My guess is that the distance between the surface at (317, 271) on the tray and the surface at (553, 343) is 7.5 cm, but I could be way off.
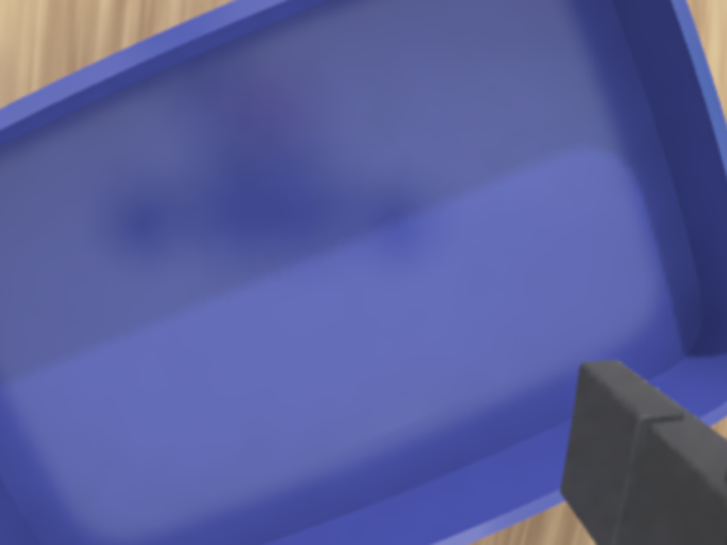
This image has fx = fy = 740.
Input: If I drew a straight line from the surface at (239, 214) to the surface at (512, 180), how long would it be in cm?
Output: 8.6
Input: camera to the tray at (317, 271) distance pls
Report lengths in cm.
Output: 22.7
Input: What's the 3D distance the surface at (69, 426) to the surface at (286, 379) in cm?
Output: 7.5
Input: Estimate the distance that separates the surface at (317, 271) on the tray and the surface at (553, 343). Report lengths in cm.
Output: 8.3
